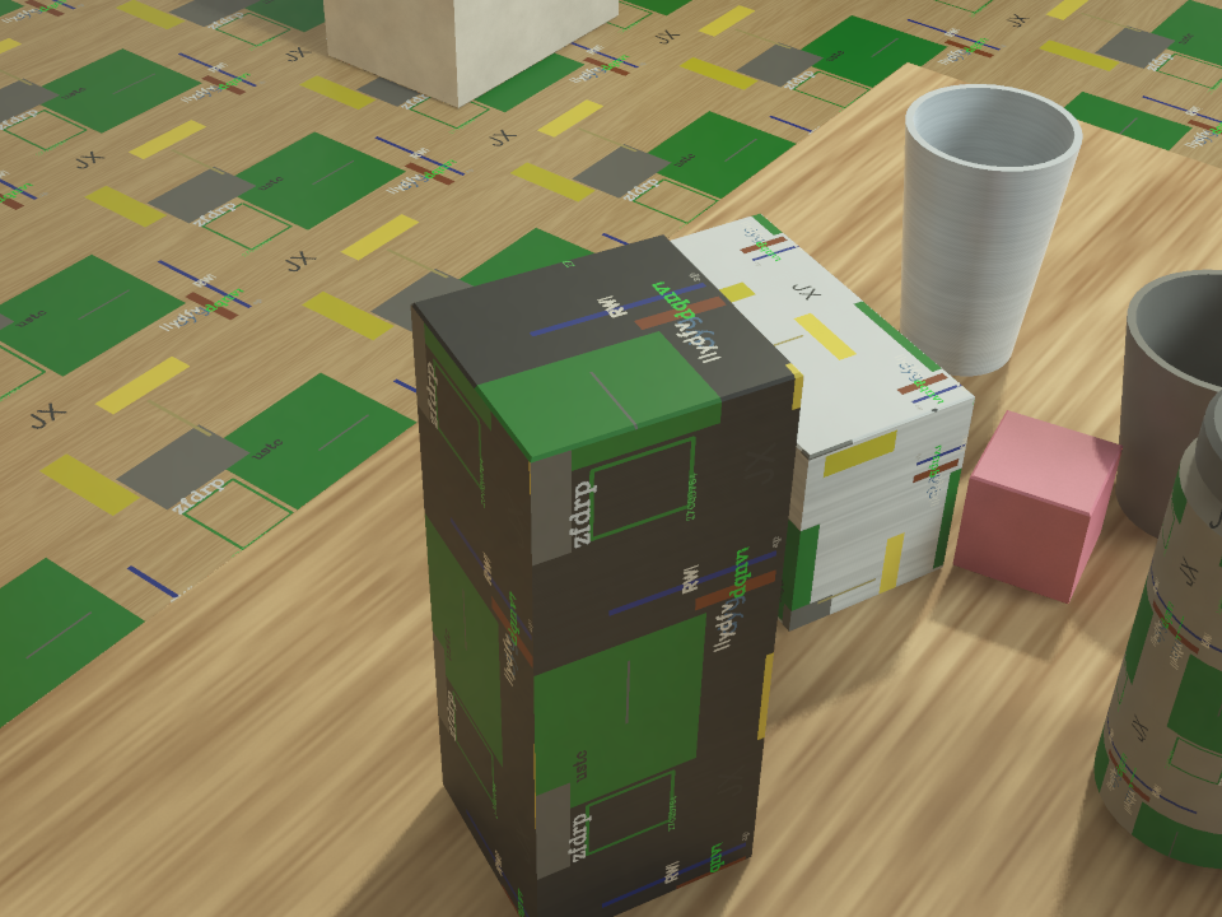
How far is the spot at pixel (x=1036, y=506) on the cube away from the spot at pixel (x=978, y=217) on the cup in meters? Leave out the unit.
0.124
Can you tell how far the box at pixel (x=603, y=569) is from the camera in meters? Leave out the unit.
0.42
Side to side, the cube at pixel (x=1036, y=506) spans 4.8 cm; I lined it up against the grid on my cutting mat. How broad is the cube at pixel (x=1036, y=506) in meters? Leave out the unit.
0.048
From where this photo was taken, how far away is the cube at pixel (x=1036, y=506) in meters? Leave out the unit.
0.598
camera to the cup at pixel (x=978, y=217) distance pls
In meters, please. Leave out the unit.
0.661
